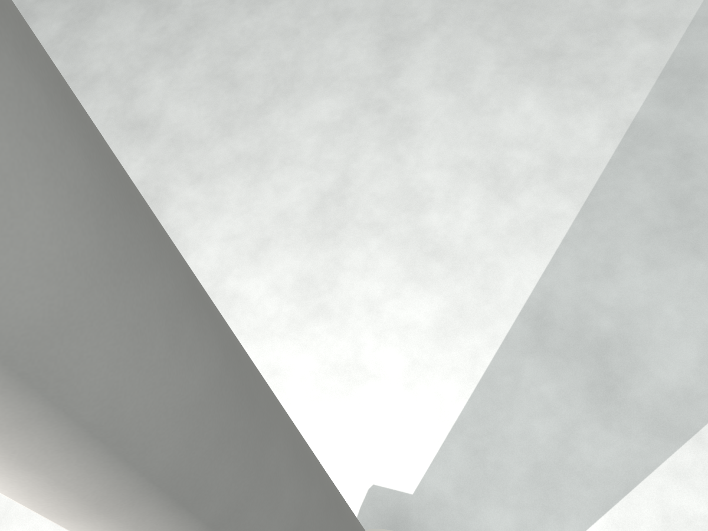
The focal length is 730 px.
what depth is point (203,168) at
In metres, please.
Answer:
0.74 m
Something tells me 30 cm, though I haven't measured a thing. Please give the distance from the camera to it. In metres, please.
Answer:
0.74 m
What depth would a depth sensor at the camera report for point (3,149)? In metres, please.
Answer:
0.102 m
